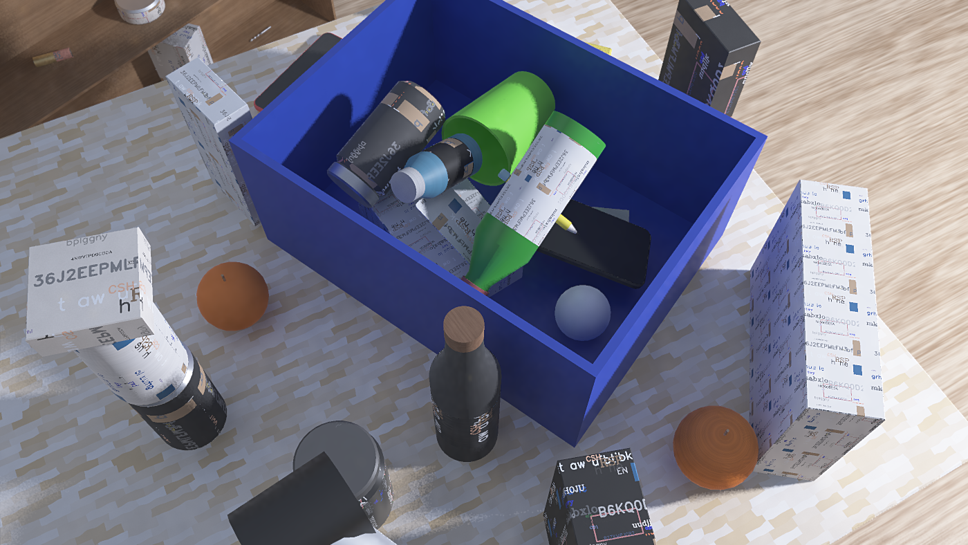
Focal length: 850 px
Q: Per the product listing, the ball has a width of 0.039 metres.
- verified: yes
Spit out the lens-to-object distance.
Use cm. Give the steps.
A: Physical size = 3.9 cm (as stated)
Endpoints: (563, 293), (602, 332)
Apparent size = √((602 - 563)² + (332 - 293)²) = 55 px
Distance from the camera = focal length · physical size / apparent size = 850 · 3.9 / 55 = 60.3 cm
